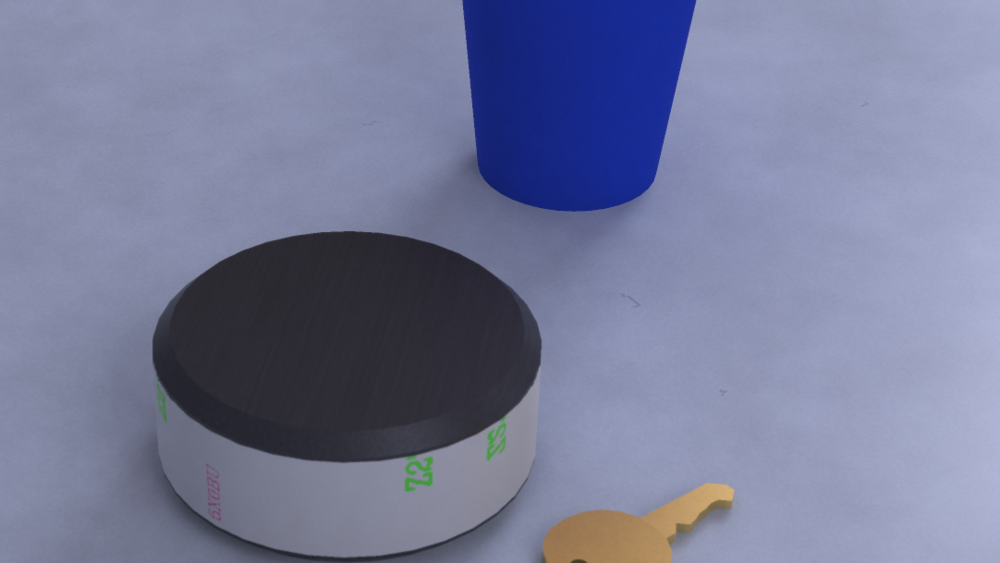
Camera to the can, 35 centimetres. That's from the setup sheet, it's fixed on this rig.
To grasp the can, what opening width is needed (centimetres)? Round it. 7
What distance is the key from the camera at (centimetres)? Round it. 36
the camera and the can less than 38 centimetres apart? yes
